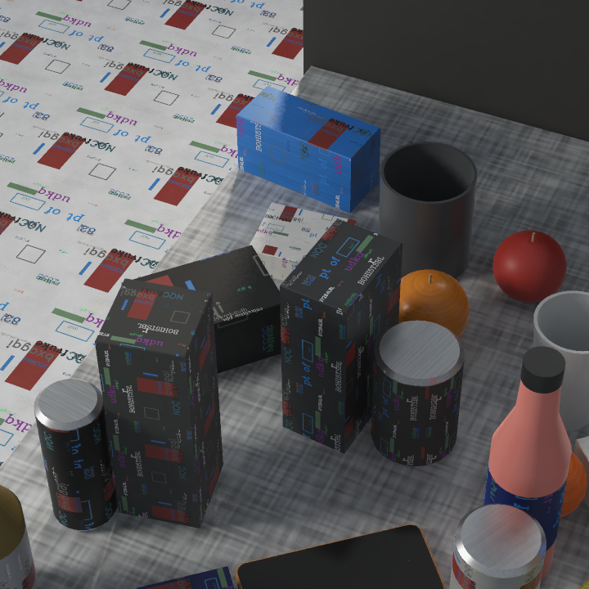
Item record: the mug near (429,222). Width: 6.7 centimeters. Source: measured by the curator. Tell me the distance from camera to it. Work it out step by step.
Actual size = 6.7 cm (given)
Edges: (379, 208), (473, 212)
Size in pixels = sqrt((473 - 379)^2 + (212 - 208)^2) = 94 px
Focal length: about 1550 px
Distance from the camera = focal length * actual size / size in pixels = 1550 * 6.7 / 94 = 110.5 cm
